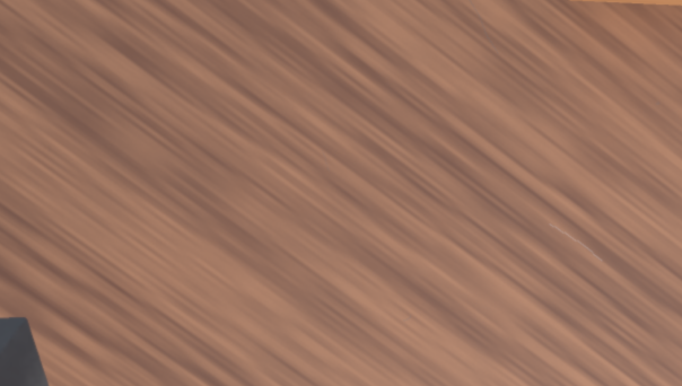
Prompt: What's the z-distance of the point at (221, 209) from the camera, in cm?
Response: about 23.6 centimeters

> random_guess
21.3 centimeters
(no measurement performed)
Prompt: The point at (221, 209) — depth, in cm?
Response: about 23.6 centimeters

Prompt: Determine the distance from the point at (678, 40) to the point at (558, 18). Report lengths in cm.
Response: about 4.7 centimeters

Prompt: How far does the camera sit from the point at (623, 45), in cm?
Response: about 23.7 centimeters

